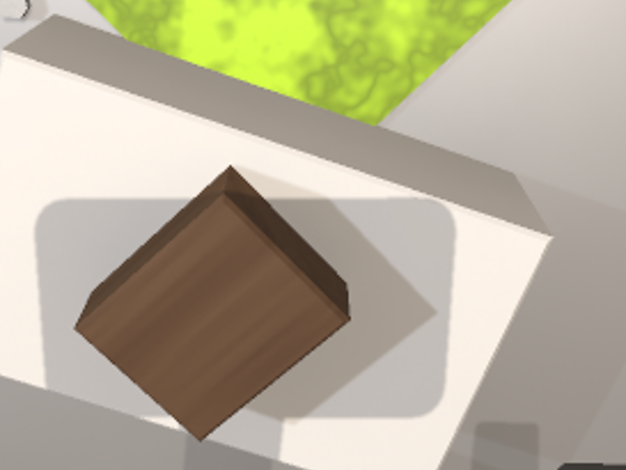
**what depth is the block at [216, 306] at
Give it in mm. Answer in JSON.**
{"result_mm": 152}

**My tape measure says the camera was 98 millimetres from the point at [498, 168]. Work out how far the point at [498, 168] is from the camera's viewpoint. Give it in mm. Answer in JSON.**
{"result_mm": 98}

